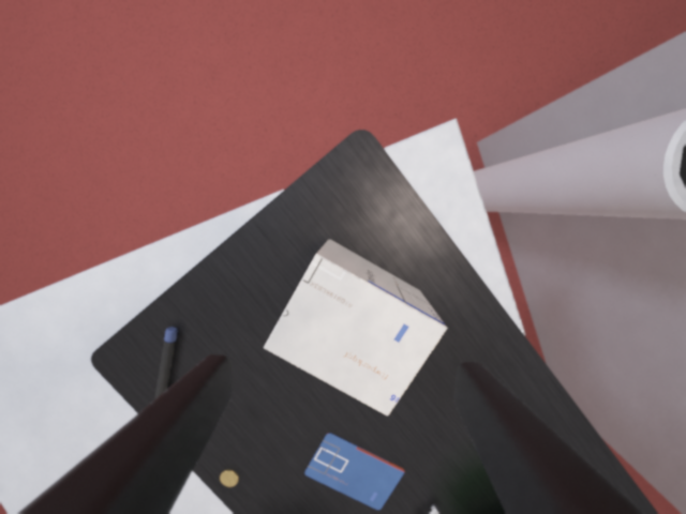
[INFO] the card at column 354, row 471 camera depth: 30.5 centimetres.
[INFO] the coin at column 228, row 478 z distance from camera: 31.1 centimetres.
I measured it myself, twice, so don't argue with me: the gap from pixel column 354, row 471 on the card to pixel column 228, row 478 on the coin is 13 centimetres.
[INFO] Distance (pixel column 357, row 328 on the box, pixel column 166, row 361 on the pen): 20.8 centimetres.
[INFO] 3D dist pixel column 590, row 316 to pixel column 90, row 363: 93.7 centimetres.
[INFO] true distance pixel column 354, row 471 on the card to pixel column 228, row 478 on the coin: 13 centimetres.
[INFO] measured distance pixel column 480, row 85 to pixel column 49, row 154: 142.1 centimetres.
